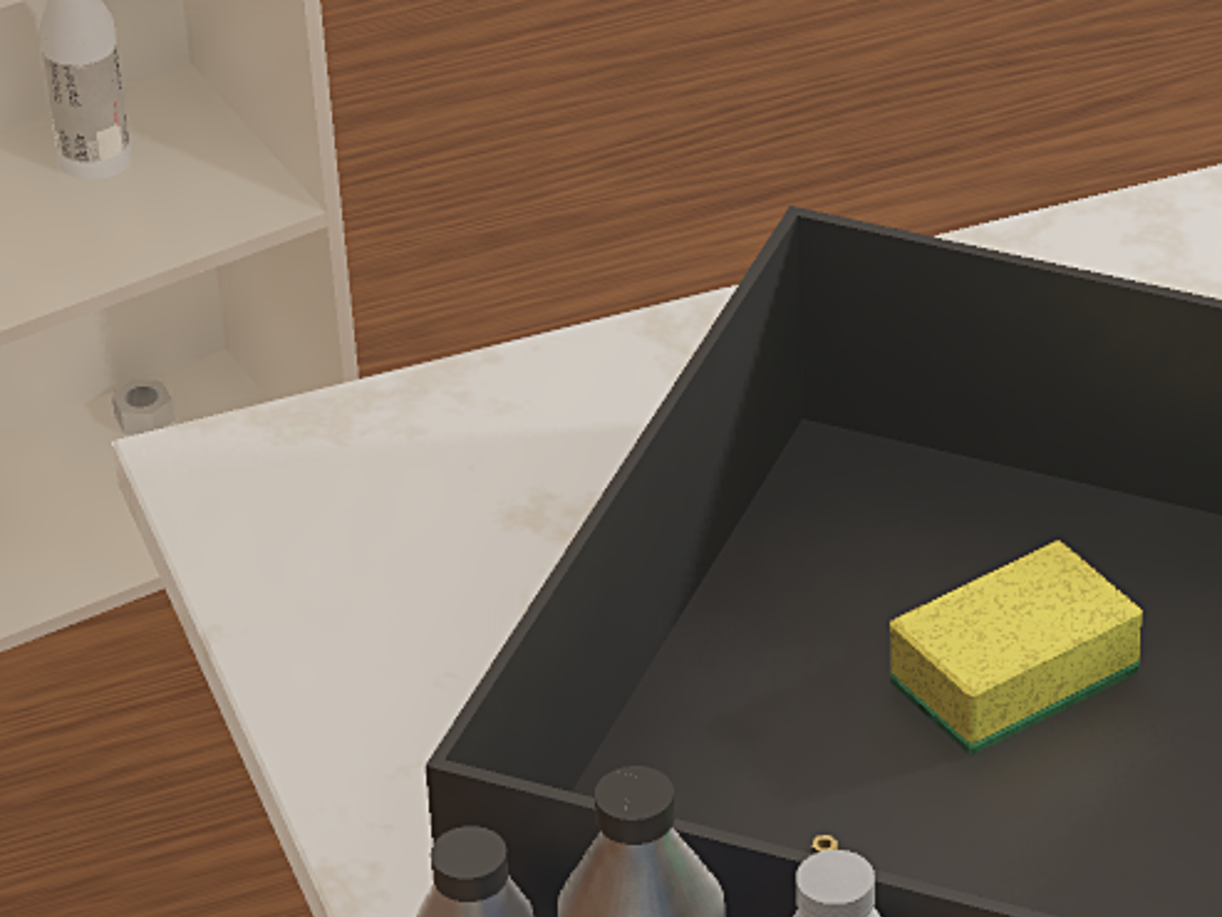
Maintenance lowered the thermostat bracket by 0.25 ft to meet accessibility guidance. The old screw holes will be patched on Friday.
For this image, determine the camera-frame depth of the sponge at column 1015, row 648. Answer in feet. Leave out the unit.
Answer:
7.3
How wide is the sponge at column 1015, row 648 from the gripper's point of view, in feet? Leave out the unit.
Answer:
0.2
